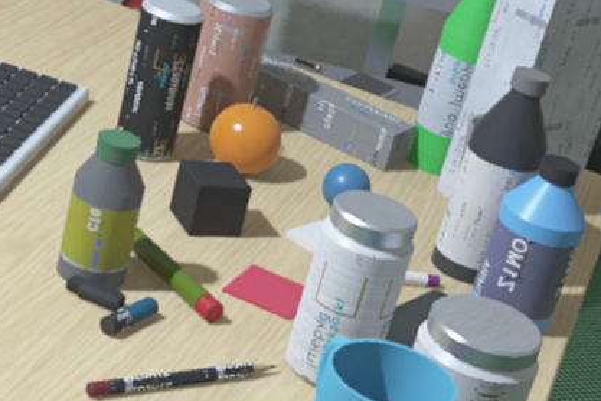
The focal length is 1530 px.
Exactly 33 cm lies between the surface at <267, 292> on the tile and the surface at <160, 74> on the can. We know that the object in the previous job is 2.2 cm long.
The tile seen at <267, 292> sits 161.1 cm from the camera.
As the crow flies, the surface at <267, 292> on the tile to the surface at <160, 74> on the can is 33 cm.
